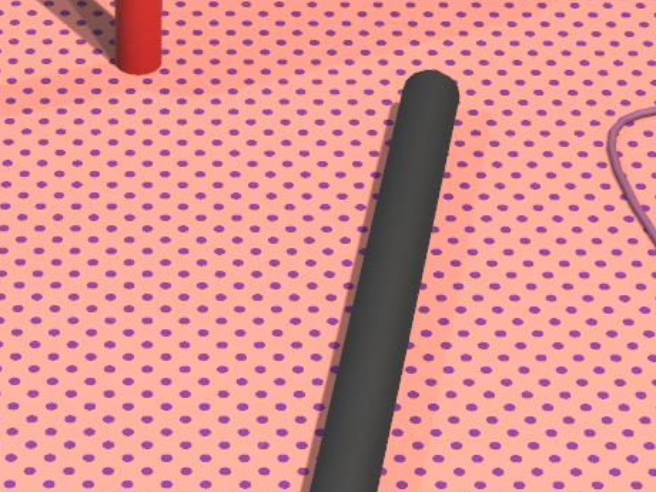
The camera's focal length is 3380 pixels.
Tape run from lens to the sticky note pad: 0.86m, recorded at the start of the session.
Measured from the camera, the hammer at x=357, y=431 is 1.27m away.
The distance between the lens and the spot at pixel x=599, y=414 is 1.32m.
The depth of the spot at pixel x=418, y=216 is 1.38m.
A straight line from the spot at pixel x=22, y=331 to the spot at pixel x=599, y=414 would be 0.23m long.
